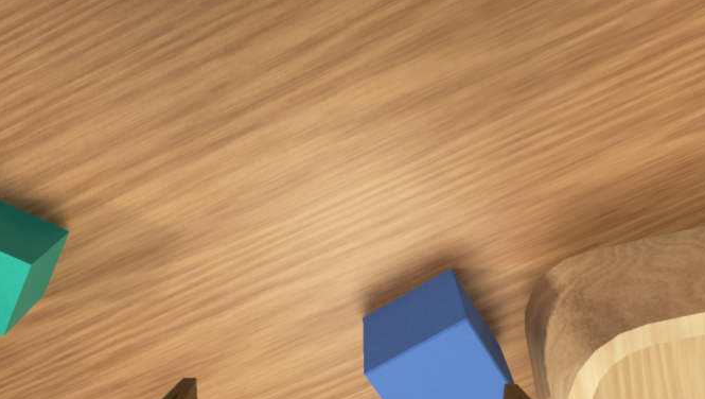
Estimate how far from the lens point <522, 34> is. approximately 7.9 in
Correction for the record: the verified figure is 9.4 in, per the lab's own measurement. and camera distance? 9.4 in
